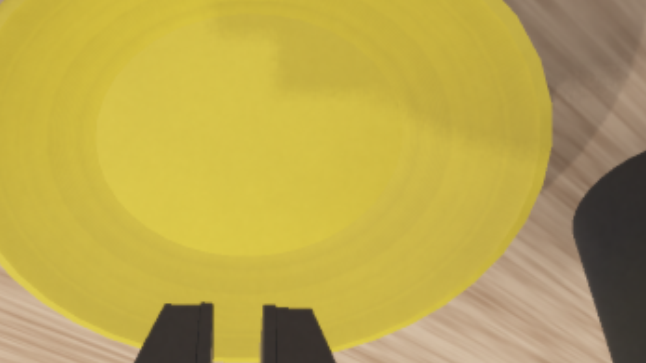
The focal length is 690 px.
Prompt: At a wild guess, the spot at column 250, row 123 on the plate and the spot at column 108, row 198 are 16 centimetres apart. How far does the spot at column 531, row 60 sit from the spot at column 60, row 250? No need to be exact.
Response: 15 centimetres.

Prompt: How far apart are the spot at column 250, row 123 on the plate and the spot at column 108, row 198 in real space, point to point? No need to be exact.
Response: 5 centimetres.

